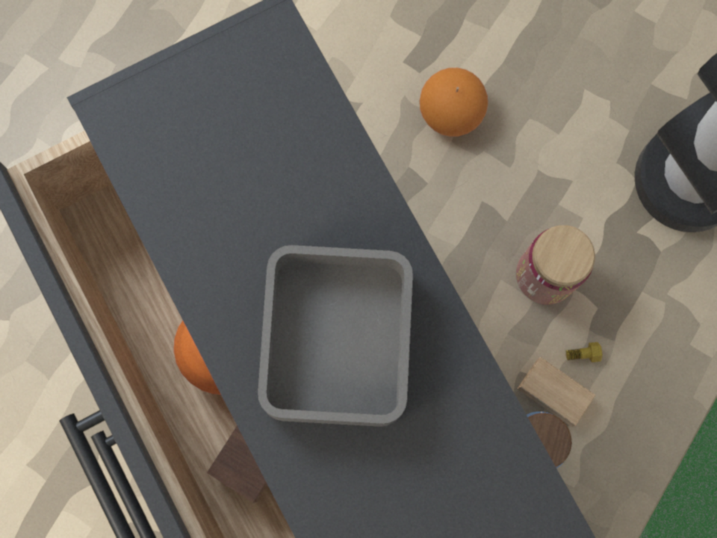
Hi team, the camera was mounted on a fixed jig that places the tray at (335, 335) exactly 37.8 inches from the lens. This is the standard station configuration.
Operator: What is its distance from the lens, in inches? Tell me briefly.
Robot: 37.8 inches from the camera.
